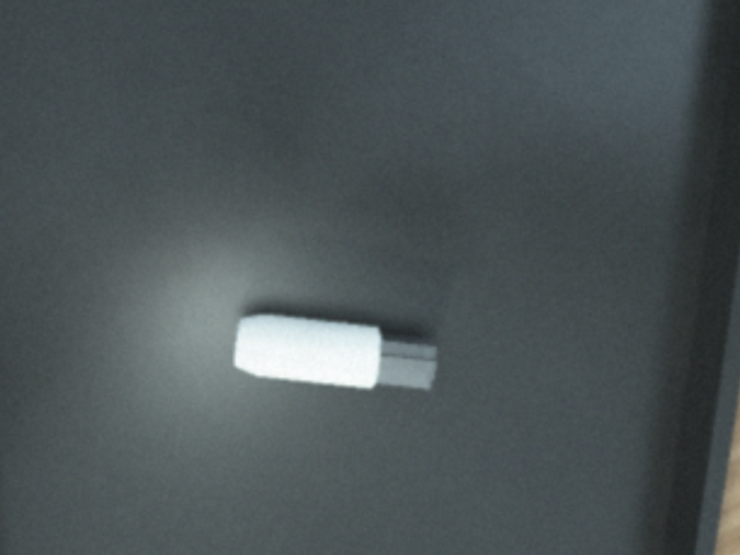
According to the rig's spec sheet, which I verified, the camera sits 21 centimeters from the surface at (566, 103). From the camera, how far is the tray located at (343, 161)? 20.7 centimeters
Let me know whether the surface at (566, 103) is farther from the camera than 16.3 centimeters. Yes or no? yes
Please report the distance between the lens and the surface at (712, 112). 21.5 centimeters
